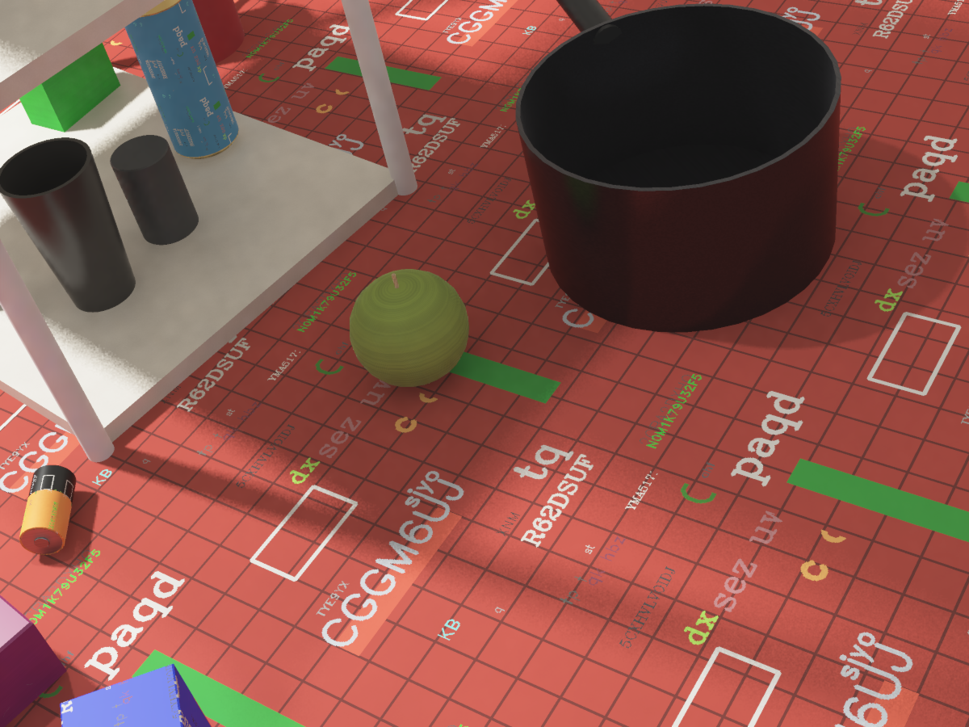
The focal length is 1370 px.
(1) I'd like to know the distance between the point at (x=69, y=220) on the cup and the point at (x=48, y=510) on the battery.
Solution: 7.8 in
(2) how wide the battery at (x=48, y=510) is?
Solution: 1 in
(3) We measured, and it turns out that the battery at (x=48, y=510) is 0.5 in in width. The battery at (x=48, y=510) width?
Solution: 0.5 in
